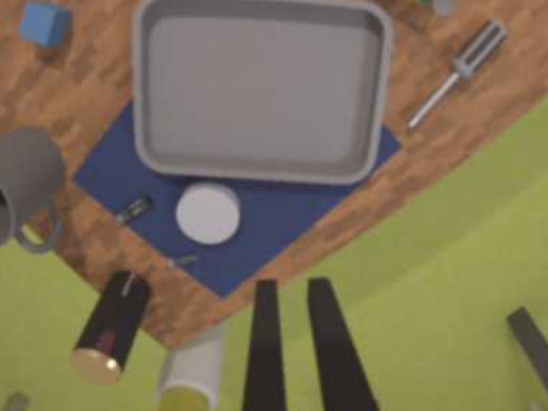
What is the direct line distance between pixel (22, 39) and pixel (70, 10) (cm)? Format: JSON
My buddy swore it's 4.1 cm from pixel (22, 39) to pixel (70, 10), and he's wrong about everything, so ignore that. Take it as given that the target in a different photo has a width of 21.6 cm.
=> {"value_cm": 6.4}
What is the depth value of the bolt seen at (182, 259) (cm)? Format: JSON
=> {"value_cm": 42.4}
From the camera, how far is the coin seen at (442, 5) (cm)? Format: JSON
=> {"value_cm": 31.1}
